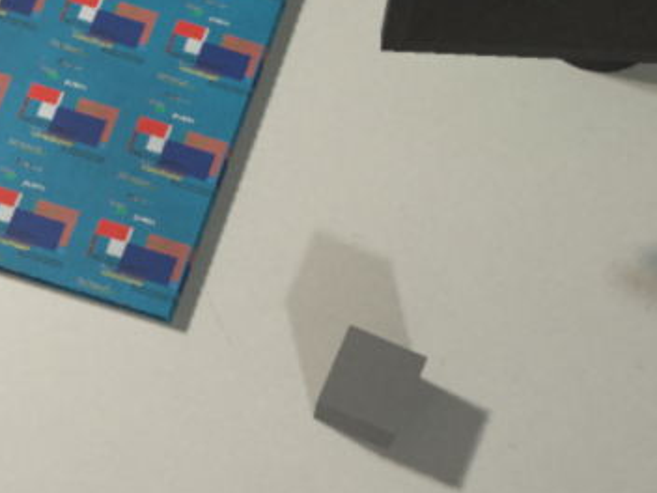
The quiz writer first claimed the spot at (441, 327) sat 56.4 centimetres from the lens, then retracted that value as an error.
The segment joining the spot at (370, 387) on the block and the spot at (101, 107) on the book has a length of 18.3 centimetres.
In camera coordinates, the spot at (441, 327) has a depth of 66.3 centimetres.
